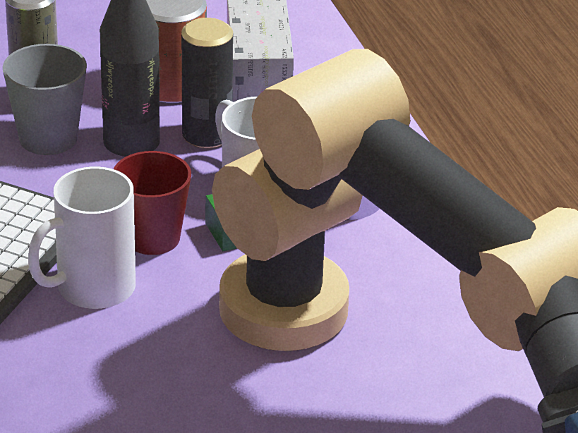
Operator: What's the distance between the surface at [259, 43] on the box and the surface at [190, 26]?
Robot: ~0.11 m
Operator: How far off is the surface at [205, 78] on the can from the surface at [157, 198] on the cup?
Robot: ~0.2 m
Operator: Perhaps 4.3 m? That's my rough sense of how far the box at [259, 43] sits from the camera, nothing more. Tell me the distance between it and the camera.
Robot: ~2.29 m
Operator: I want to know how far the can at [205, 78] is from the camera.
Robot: ~2.2 m
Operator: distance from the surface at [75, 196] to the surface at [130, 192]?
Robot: ~0.07 m
